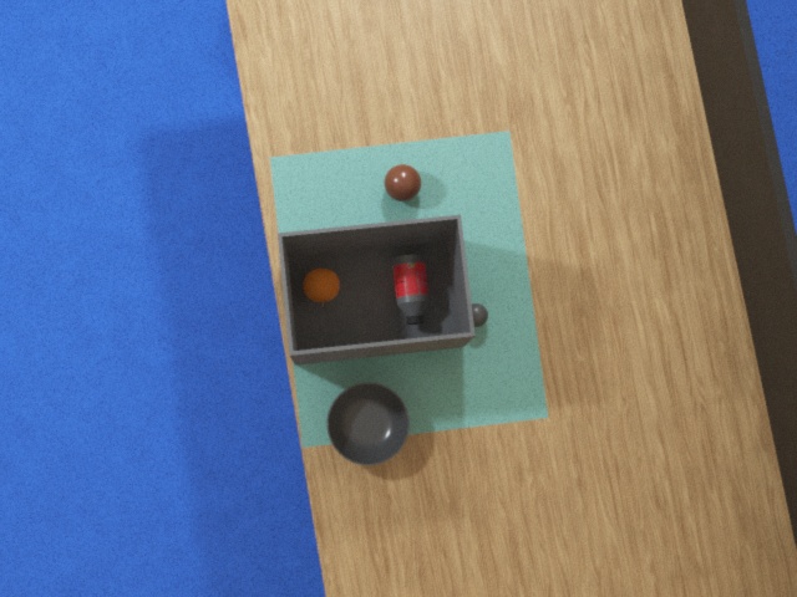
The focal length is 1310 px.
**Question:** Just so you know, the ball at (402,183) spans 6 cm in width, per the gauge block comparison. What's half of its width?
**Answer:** 3 cm.

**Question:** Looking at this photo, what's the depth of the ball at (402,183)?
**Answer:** 217 cm.

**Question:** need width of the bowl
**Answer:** 13 cm.

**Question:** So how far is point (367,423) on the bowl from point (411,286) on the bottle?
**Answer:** 24 cm.

